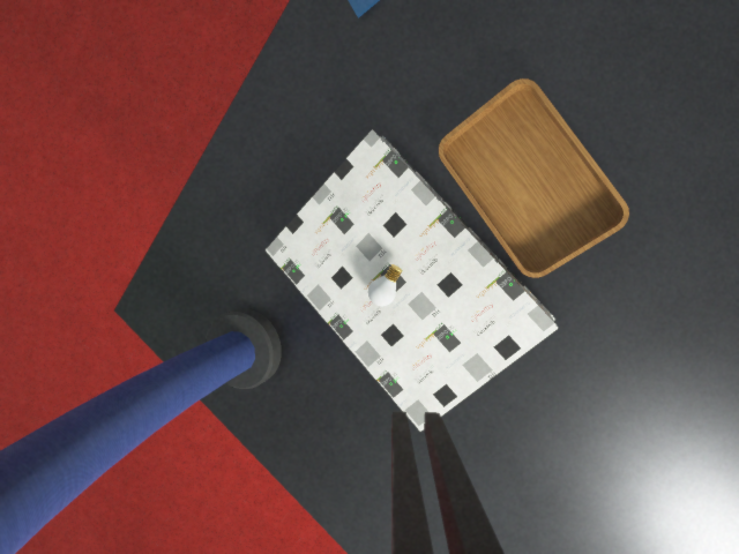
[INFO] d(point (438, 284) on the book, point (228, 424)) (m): 0.32
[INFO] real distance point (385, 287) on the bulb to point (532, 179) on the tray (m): 0.16
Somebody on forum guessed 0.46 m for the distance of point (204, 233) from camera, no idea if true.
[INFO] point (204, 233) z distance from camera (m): 0.5
